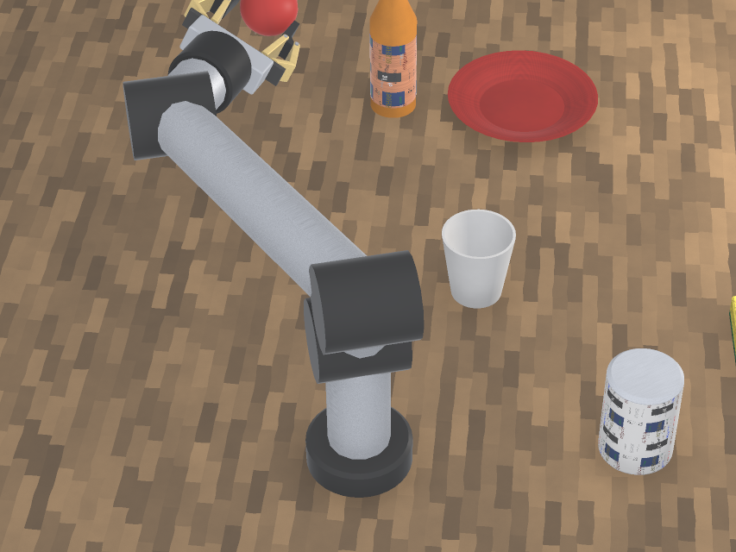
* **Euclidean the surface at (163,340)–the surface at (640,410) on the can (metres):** 0.52
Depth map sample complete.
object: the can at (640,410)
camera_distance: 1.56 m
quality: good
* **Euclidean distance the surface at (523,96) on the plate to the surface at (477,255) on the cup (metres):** 0.29
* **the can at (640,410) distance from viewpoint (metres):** 1.56
